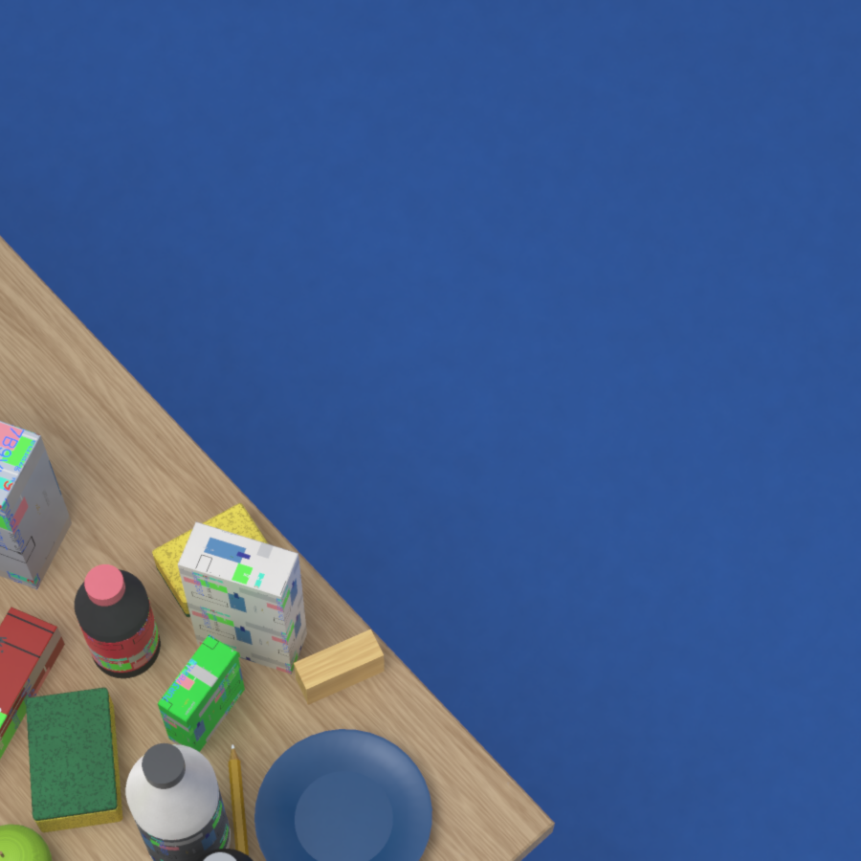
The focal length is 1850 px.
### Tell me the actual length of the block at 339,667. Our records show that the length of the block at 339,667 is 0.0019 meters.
About 0.07 meters, going by the photo. Is 0.0019 meters a typo?

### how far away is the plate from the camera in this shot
About 1.5 meters from the camera.

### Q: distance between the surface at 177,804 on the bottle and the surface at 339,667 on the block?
Close to 0.22 meters.

